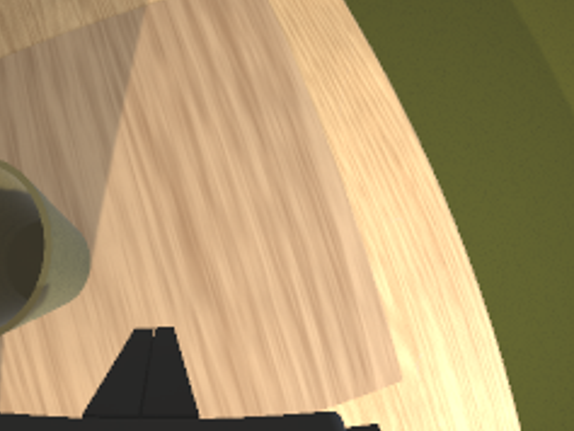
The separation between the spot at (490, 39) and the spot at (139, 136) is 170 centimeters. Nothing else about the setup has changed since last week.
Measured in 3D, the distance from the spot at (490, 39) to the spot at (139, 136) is 170 centimeters.
